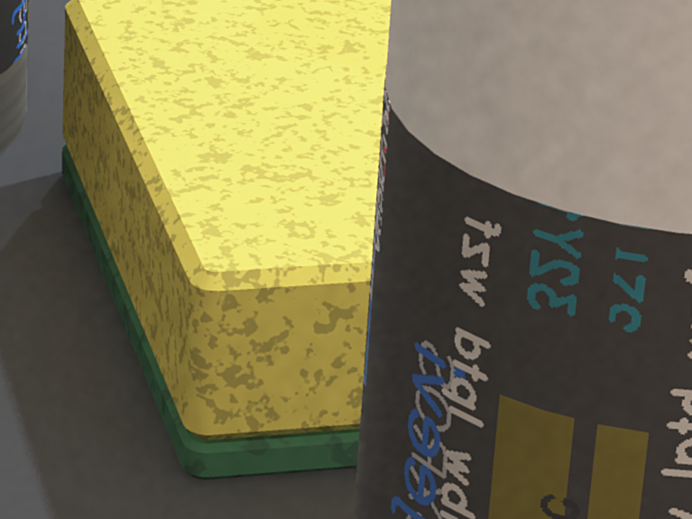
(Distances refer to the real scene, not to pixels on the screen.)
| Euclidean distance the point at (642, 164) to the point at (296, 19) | 25.7 cm |
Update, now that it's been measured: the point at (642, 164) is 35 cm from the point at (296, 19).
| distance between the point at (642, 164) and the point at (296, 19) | 35 cm |
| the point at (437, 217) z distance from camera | 41.3 cm |
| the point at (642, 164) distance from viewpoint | 39.2 cm |
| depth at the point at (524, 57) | 39.3 cm |
